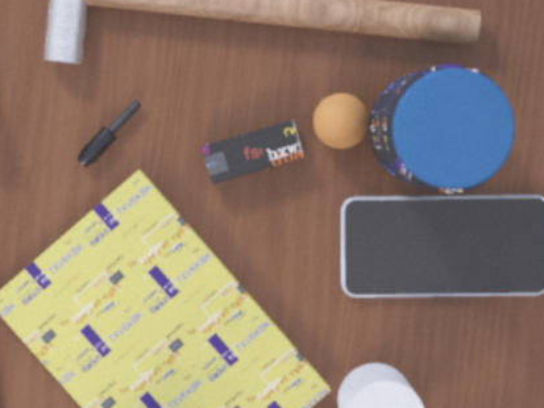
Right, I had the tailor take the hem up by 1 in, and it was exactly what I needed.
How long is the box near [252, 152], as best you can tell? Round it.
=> Looks like 3 in.
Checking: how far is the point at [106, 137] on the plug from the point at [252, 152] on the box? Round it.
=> My estimate is 4 in.
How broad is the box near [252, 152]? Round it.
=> Roughly 1 in.
